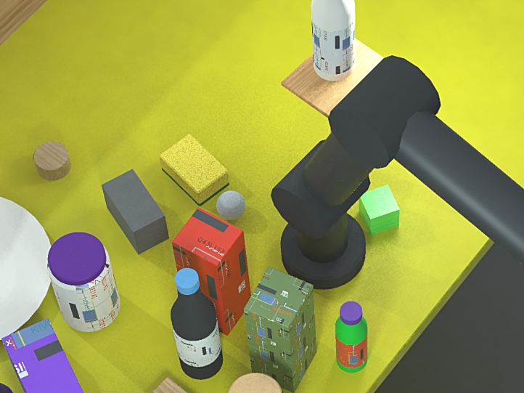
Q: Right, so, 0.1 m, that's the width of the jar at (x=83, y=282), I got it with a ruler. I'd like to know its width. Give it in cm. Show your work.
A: True span ≈ 10.0 cm (your figure)
So the width is 10.0 cm.
